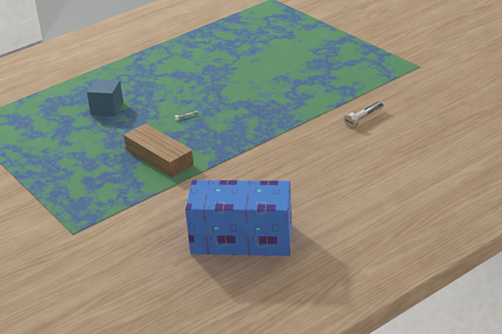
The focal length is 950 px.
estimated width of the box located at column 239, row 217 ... 12.8 cm.
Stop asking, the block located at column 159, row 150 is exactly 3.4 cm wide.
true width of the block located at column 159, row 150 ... 3.4 cm.
